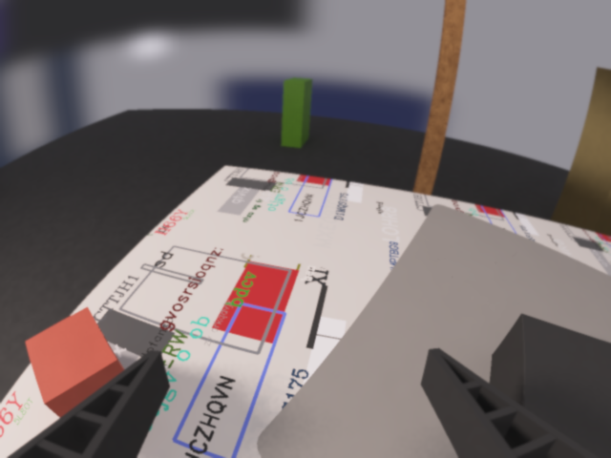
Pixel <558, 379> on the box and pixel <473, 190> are 273.4 centimeters apart.
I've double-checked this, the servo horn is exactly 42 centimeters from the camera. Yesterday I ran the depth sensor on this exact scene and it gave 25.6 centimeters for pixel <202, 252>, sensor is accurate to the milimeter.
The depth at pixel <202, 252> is 25.6 centimeters.
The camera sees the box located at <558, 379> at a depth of 10.7 centimeters.
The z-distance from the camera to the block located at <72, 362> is 10.6 centimeters.
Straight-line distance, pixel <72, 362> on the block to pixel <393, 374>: 17.5 centimeters.
